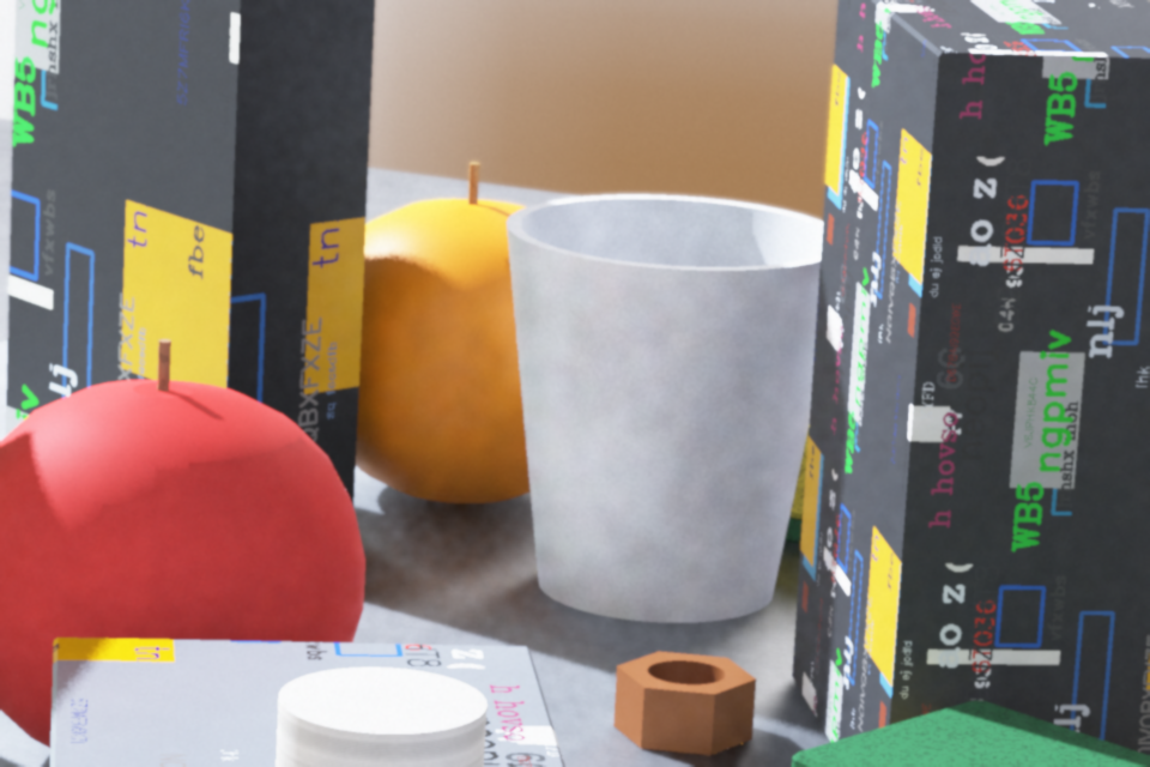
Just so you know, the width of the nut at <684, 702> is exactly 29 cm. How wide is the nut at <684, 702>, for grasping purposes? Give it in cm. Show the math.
29 cm can't be right, so I'll go by the picture.
Distance from the camera ≈ 95.1 cm
Edges: (616, 697), (754, 710)
Apparent size = √((754 - 616)² + (710 - 697)²) = 139 px
Focal length ≈ 4520 px
True size = distance from the camera · apparent size / focal length = 95.1 · 139 / 4520 = 2.9 cm
